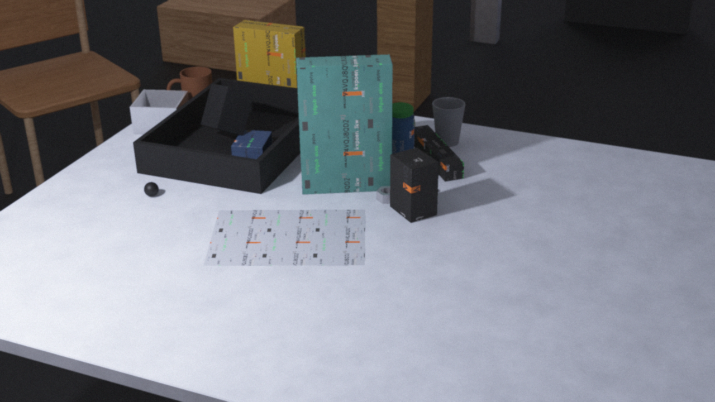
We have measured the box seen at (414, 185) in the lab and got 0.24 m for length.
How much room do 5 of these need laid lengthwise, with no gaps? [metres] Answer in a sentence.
It works out to 1.2 m.
